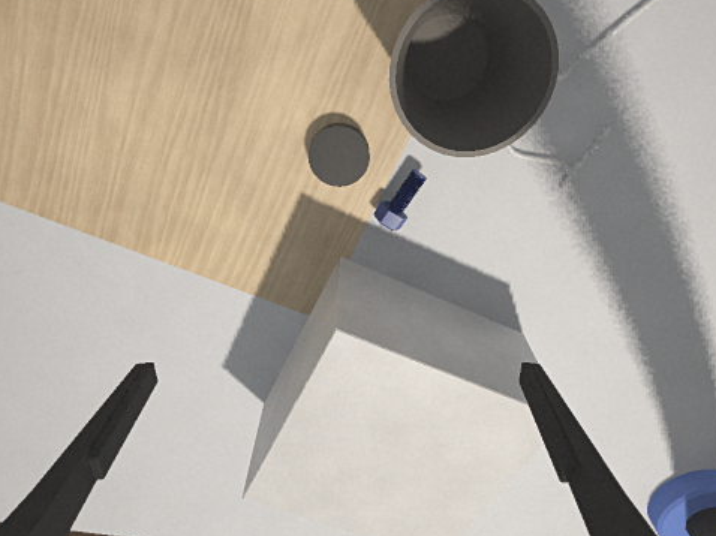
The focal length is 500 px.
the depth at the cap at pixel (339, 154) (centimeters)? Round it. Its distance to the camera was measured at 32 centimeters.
32 centimeters
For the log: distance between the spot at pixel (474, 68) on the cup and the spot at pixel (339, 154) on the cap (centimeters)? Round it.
10 centimeters
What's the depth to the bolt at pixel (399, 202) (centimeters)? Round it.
33 centimeters
